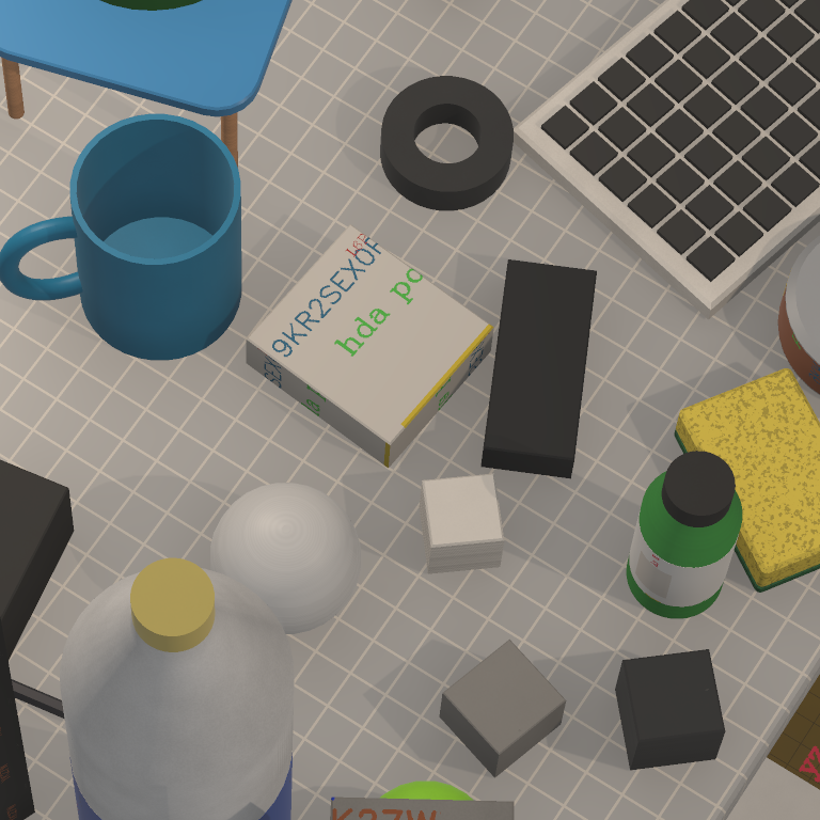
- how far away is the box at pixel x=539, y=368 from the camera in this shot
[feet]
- 5.4 feet
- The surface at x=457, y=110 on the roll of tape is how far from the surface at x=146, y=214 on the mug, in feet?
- 0.5 feet
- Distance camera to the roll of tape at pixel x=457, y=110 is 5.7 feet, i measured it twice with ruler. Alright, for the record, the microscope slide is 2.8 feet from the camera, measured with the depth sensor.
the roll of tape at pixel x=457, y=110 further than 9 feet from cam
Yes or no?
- No
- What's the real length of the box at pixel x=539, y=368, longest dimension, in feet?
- 0.3 feet
